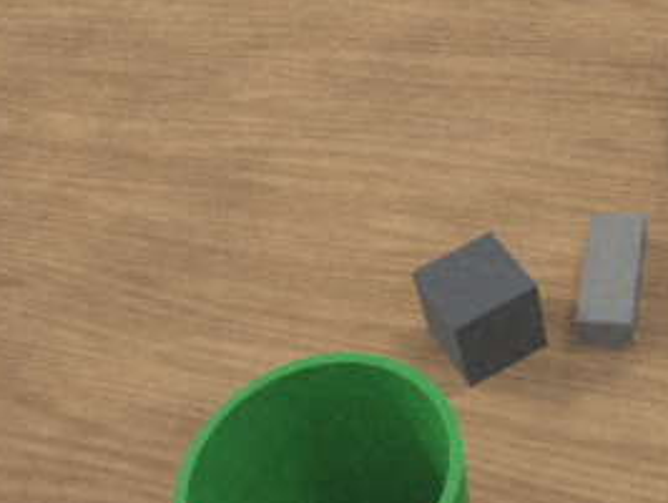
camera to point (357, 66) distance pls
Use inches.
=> 19.4 inches
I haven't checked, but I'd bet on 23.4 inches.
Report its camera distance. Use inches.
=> 19.4 inches
